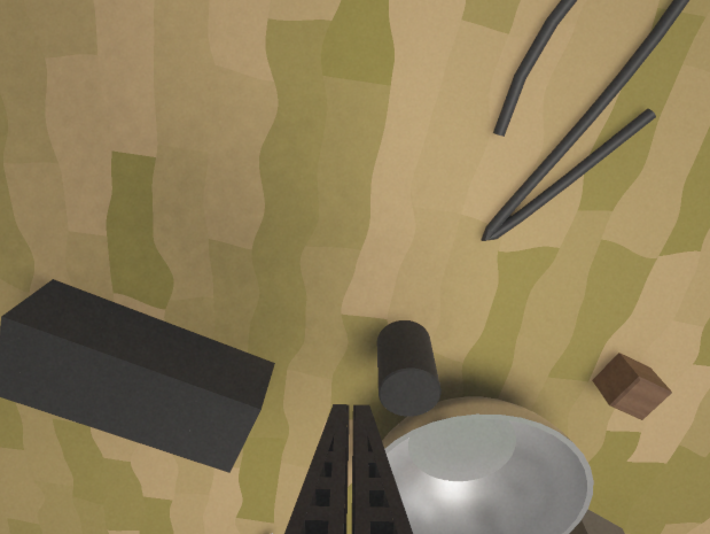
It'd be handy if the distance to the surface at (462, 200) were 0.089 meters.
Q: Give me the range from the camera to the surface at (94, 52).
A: The distance between the lens and the surface at (94, 52) is 0.183 meters.
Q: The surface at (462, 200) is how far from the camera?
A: Measured from the camera, the surface at (462, 200) is 0.207 meters away.
